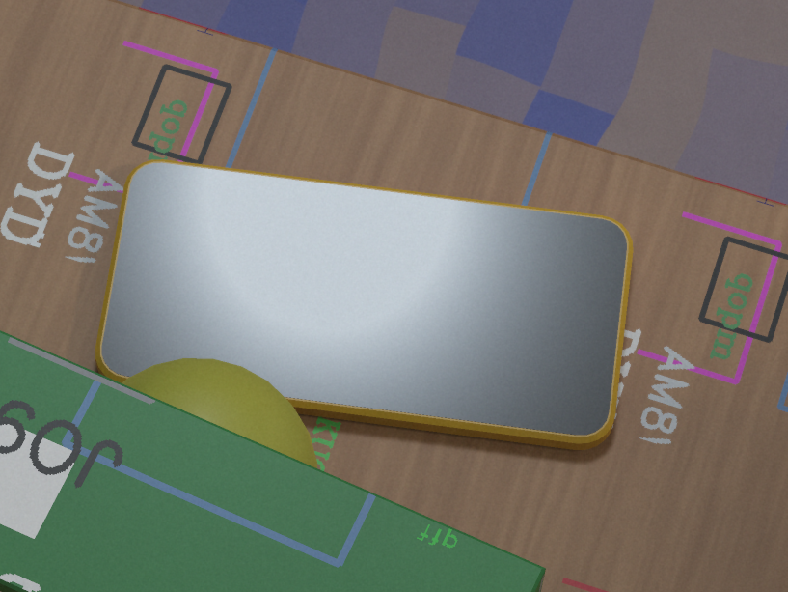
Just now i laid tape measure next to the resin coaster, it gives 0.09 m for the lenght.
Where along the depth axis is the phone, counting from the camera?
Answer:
0.996 m
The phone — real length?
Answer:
0.152 m
